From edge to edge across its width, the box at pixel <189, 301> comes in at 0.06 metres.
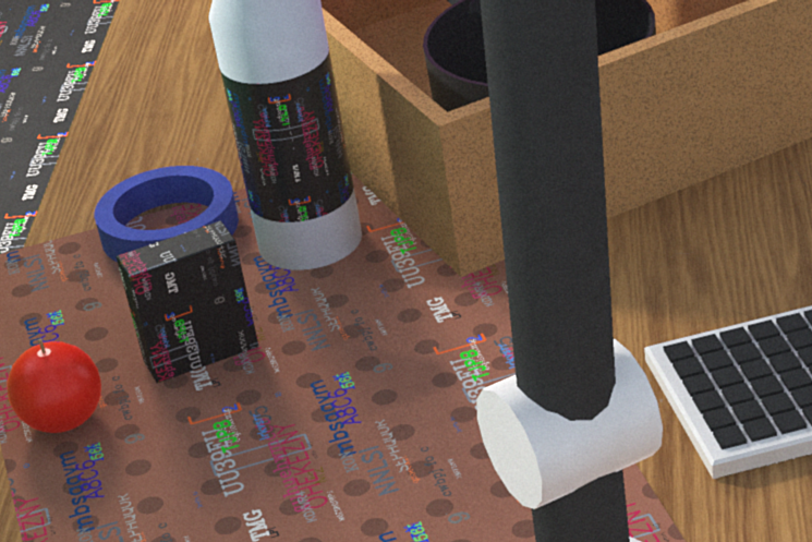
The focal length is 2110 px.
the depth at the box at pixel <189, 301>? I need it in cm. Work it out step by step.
True span ≈ 6.0 cm (your figure)
Opposite edges: (133, 320), (245, 283)
Span in the image = √((245 - 133)² + (320 - 283)²) = 118 px
Depth = focal length · true span / span in the image = 2110 · 6.0 / 118 = 107.3 cm
